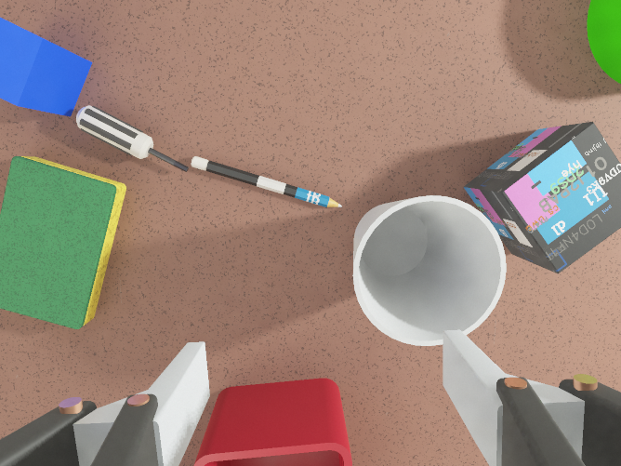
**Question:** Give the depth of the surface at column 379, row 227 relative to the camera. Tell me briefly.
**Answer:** The camera is separated from the surface at column 379, row 227 by 35.8 cm.

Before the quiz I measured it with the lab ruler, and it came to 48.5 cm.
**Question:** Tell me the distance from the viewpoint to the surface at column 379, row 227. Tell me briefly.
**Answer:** The camera sees the surface at column 379, row 227 at a depth of 48.5 cm.

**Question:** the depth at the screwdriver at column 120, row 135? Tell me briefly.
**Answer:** The distance between the lens and the screwdriver at column 120, row 135 is 44.6 cm.

